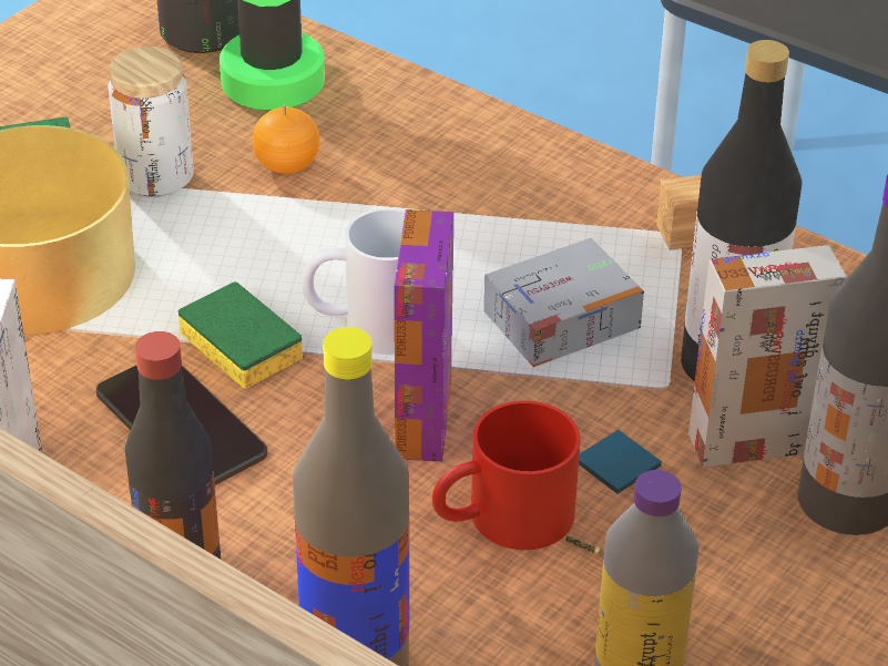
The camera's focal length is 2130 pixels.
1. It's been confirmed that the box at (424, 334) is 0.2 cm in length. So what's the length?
That 0.2 cm doesn't fit this picture. I'd estimate 0.2 meters.
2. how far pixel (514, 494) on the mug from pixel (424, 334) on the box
approx. 0.14 meters
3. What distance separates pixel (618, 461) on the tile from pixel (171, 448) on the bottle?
approx. 0.39 meters
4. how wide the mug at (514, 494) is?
approx. 0.09 meters
